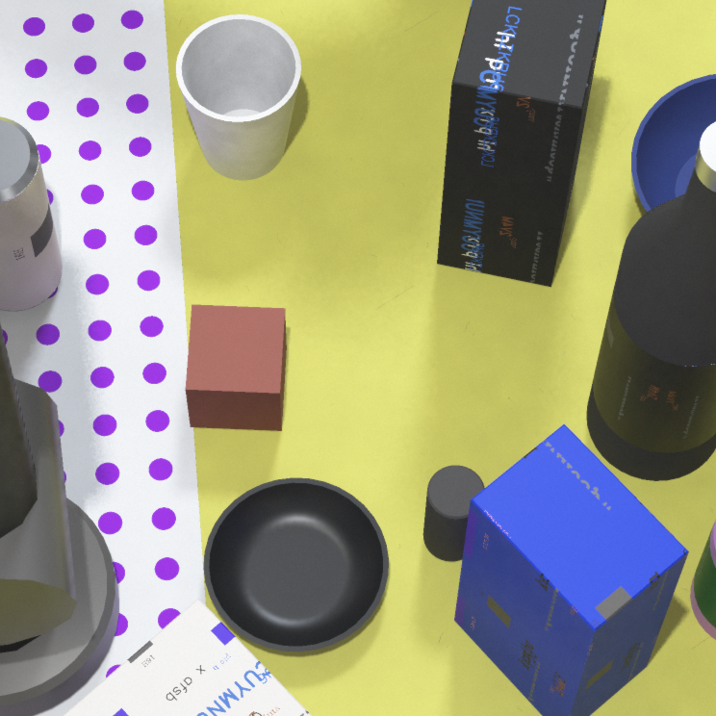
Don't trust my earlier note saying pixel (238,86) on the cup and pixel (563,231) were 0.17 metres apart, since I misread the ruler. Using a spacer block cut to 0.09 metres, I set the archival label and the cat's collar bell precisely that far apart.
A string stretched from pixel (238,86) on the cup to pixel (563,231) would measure 0.21 metres.
